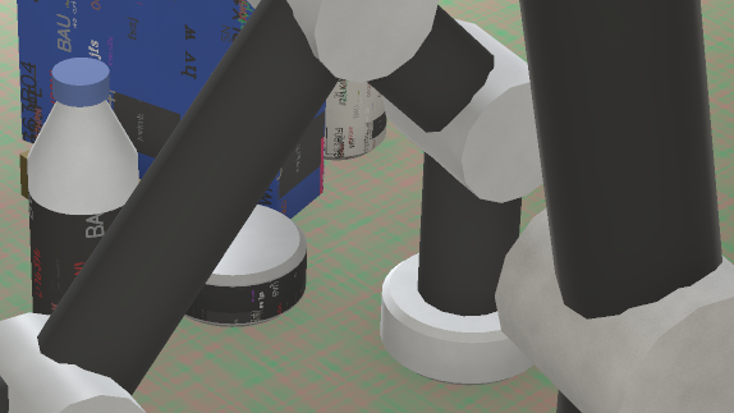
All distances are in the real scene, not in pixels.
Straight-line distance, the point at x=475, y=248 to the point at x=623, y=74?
31 centimetres.
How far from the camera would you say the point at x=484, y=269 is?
143 centimetres.
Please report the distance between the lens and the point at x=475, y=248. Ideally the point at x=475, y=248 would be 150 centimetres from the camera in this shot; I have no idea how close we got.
142 centimetres.
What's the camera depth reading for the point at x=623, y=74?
113 centimetres.
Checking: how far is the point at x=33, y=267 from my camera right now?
143 centimetres.
